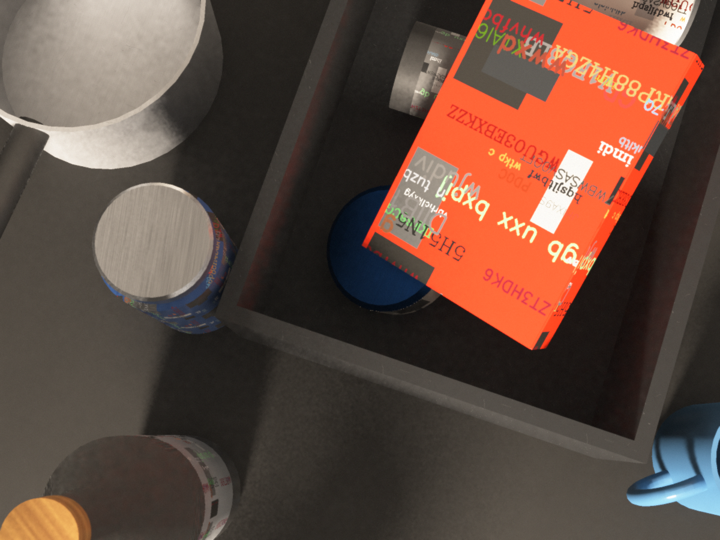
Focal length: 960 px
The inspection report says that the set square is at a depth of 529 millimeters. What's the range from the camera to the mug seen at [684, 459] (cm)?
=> 59.3
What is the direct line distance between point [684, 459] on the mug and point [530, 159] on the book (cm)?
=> 21
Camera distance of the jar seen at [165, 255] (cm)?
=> 53
